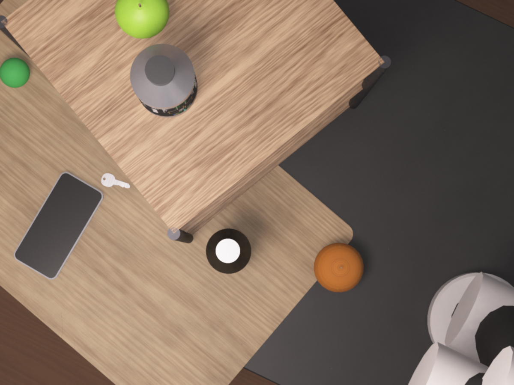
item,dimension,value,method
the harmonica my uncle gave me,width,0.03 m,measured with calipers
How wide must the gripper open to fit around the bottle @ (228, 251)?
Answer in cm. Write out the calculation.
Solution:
Distance ≈ 163.0 cm
Edges: (206, 251), (251, 251)
Size in the image = 251 - 206 = 45 px
Focal length ≈ 1250 px
True size = distance × size in the image / focal length = 163.0 × 45 / 1250 = 5.9 cm
